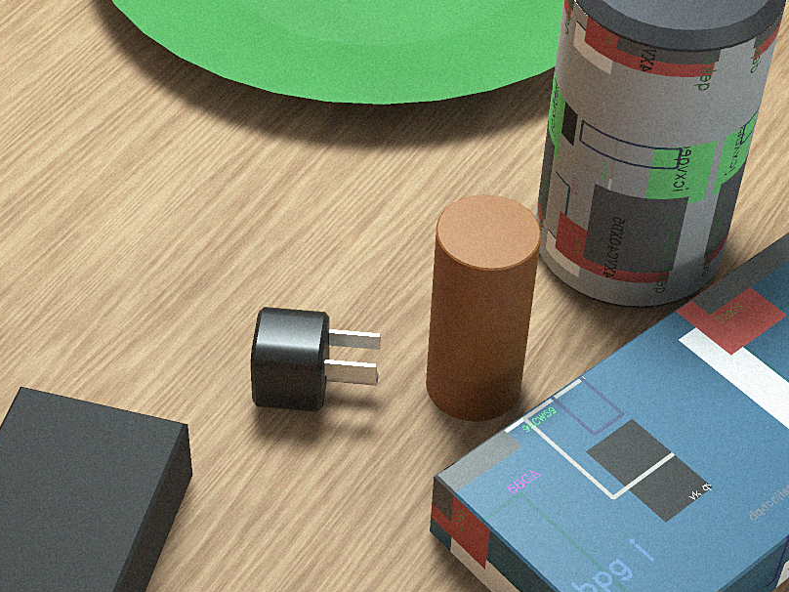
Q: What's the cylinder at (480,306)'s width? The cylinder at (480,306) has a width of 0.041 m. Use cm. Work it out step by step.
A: Real size ≈ 4.1 cm (your figure)
So the width is 4.1 cm.
